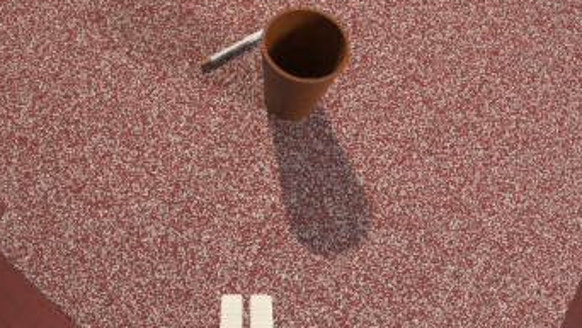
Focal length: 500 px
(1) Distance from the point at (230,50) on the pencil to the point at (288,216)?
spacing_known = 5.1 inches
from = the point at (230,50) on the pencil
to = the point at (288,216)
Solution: 5.1 inches
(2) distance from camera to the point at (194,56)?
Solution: 14.2 inches
